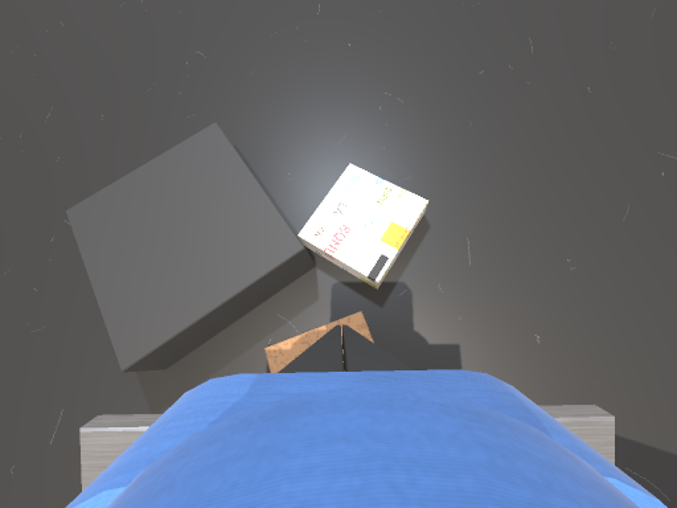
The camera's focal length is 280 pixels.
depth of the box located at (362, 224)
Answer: That's 209 mm.
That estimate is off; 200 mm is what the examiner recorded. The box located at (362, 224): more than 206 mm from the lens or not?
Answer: Nope.
